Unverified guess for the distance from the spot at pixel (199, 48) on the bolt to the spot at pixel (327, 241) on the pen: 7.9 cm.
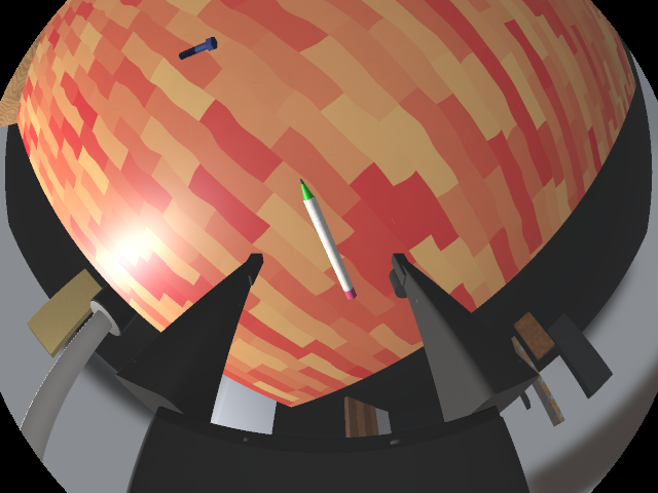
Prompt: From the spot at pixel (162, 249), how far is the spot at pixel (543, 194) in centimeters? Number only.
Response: 44.9

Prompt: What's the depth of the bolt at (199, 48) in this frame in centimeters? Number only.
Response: 11.2

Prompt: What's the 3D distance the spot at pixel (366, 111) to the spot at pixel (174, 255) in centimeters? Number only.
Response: 24

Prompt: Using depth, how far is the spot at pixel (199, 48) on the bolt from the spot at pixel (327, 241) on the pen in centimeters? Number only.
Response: 21

